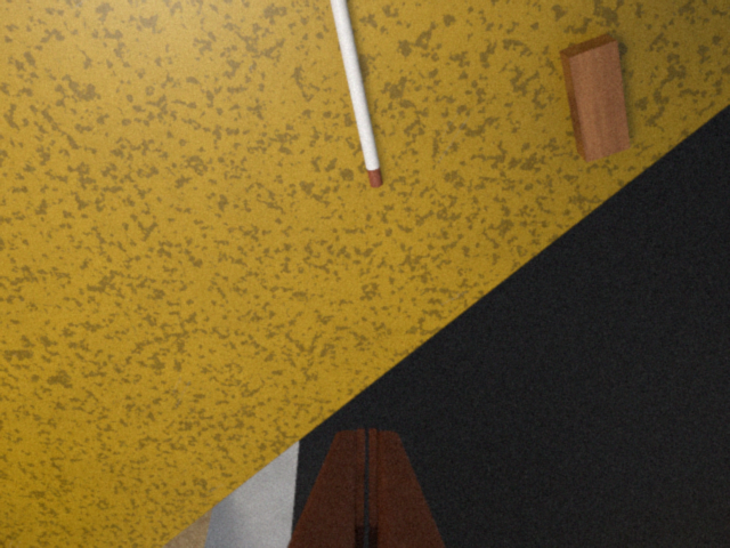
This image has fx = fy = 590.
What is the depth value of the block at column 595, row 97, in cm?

37.7cm.

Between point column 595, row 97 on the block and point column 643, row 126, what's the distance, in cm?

5.7cm.

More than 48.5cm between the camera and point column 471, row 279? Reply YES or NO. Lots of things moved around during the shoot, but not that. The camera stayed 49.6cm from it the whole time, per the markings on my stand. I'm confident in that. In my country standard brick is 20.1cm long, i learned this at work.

YES.

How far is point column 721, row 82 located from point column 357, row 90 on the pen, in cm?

25.5cm.

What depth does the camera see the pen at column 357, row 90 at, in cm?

39.6cm.

